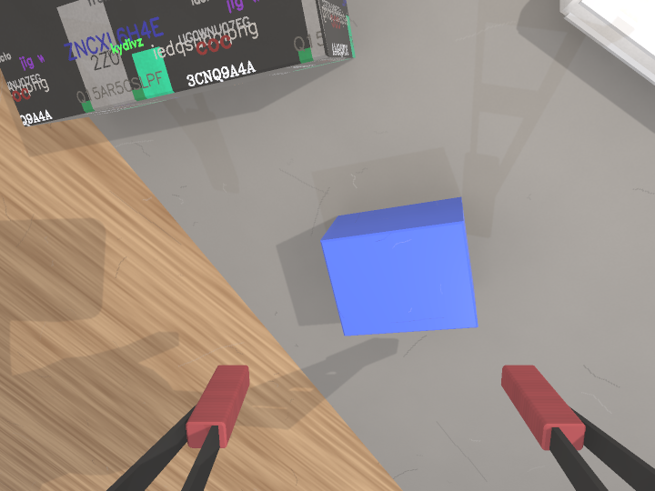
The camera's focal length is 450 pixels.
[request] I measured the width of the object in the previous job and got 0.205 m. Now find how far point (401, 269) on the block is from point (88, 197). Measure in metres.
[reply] 0.161 m.
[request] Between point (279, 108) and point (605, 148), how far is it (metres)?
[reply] 0.122 m.
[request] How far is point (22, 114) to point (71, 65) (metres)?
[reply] 0.03 m.
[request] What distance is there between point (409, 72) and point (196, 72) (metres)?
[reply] 0.076 m.
